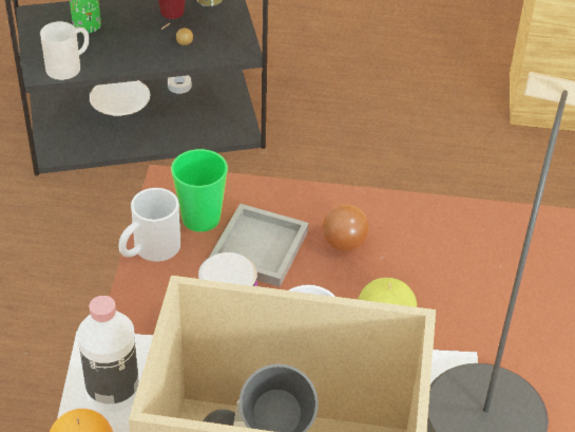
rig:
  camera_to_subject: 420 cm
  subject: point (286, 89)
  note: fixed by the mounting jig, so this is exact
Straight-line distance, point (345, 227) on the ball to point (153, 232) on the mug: 36 cm.
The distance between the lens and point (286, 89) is 420 cm.
